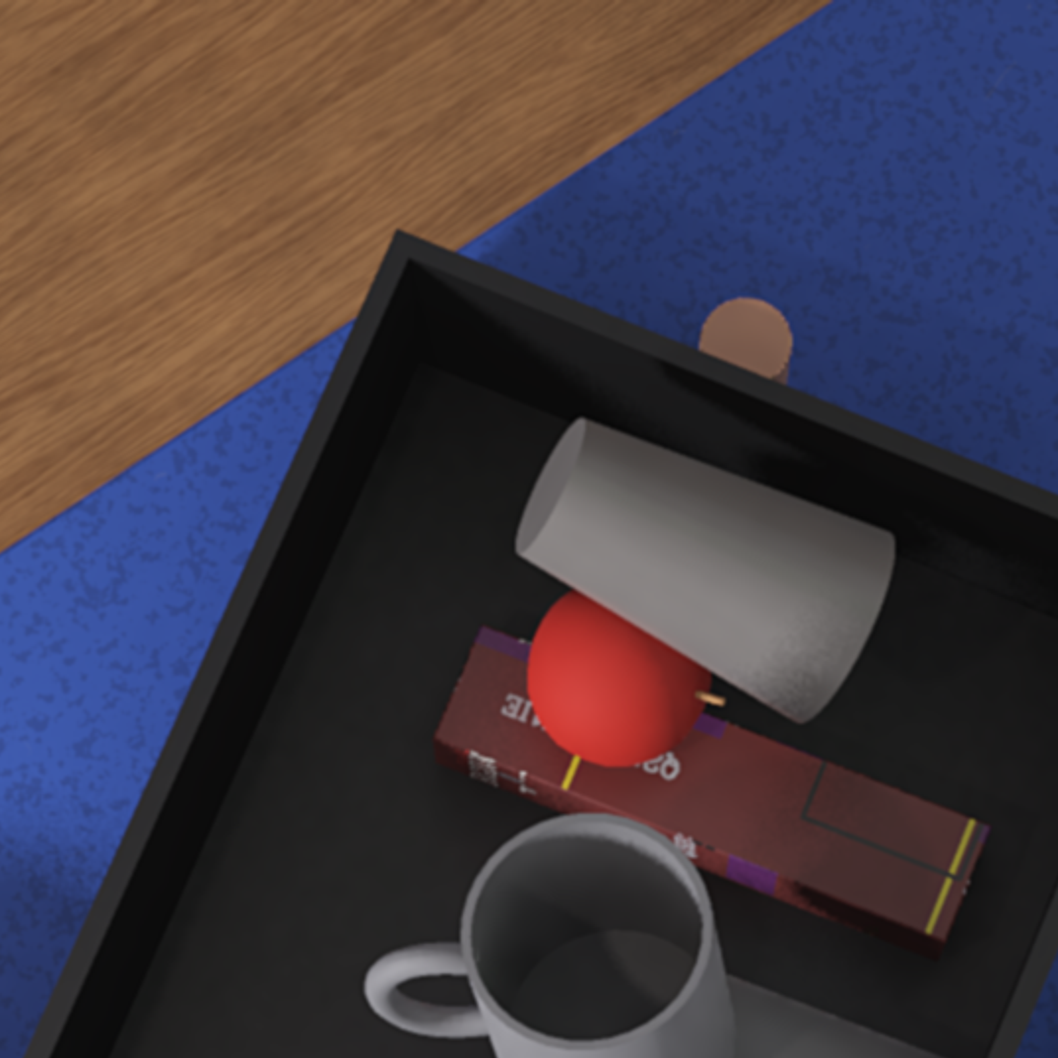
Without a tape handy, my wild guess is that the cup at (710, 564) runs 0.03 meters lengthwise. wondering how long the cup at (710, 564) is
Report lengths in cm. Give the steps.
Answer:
Depth ≈ 161.9 cm
Edge pixels: (540, 476), (866, 639)
Size in pixels = √((866 − 540)² + (639 − 476)²) = 364 px
Focal length ≈ 4900 px
Real size = depth × size in pixels / focal length = 161.9 × 364 / 4900 = 12.0 cm
